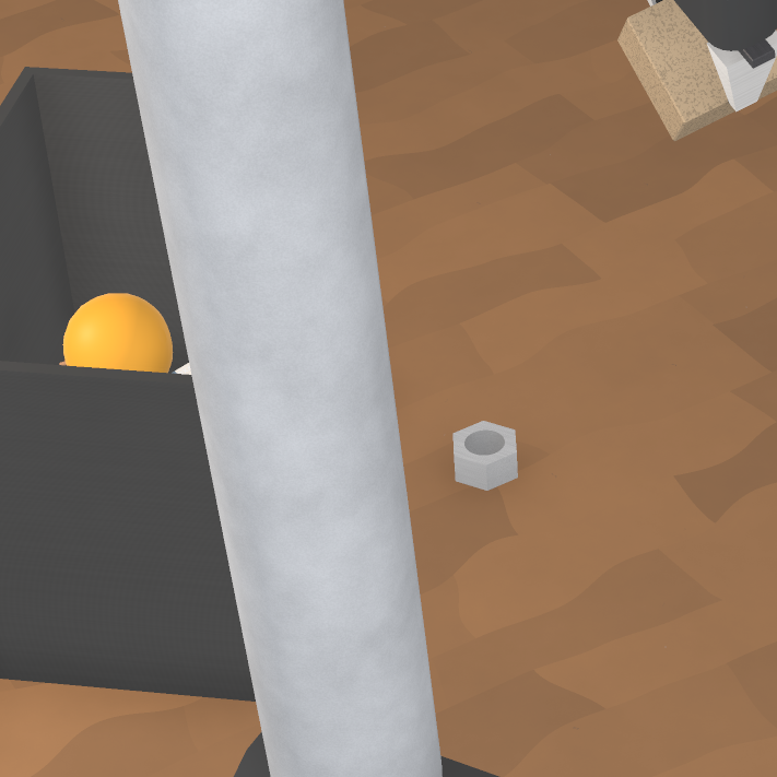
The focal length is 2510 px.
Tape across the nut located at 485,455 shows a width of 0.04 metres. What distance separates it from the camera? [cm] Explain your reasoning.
Physical size ~ 4.0 cm (from the question)
Opposite edges: (454, 457), (516, 454)
Apparent size = sqrt((516 - 454)**2 + (457 - 454)**2) = 62 px
Depth = focal length * physical size / apparent size = 2510 * 4.0 / 62 = 161.9 cm
